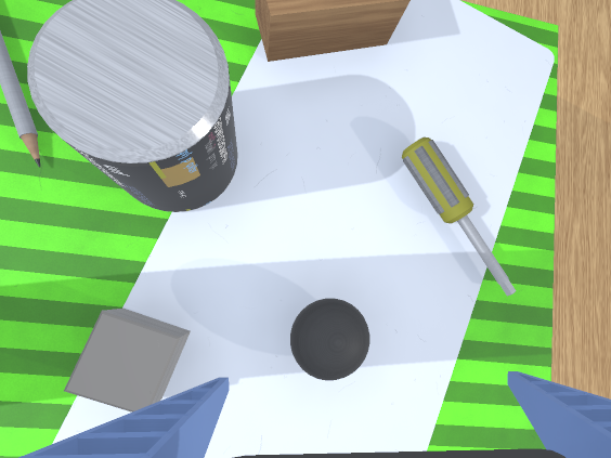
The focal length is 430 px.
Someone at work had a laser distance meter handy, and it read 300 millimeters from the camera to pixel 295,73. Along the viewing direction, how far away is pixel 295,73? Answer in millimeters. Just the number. 300
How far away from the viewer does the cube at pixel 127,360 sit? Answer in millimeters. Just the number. 223
